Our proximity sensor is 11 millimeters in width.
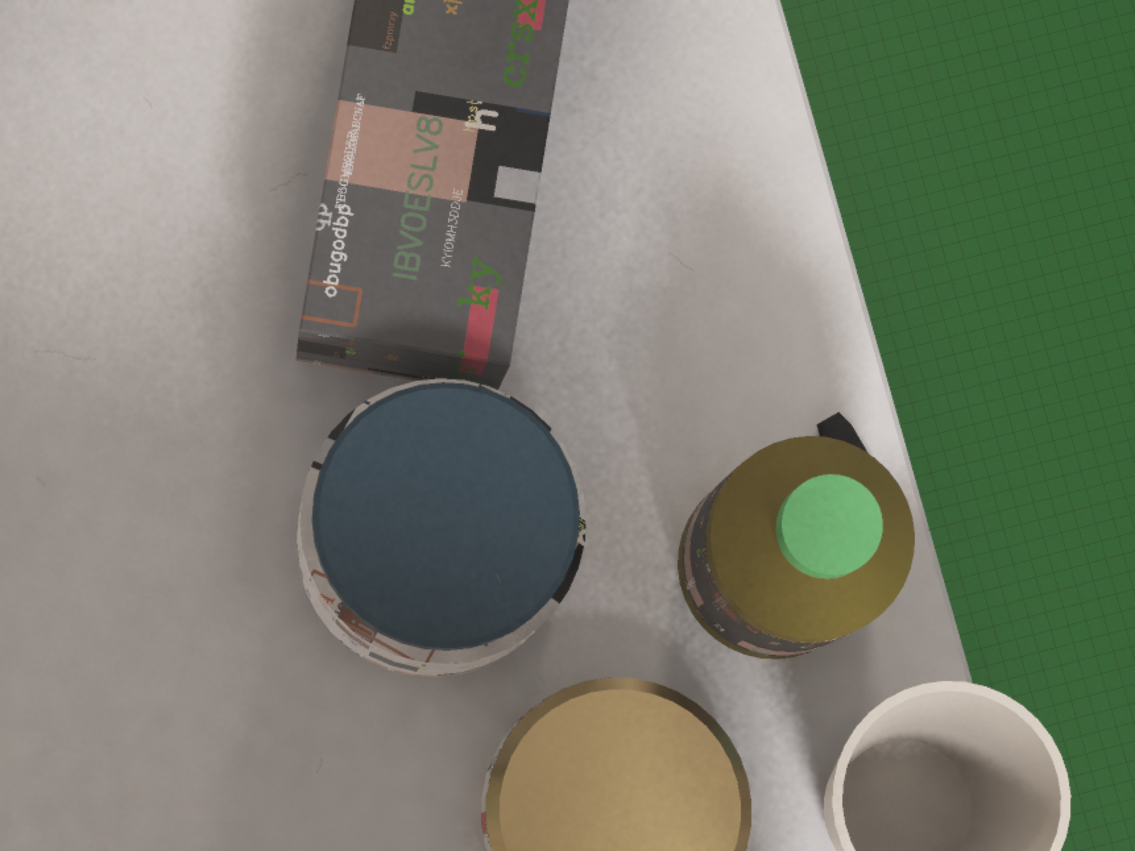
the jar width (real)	98 millimeters.
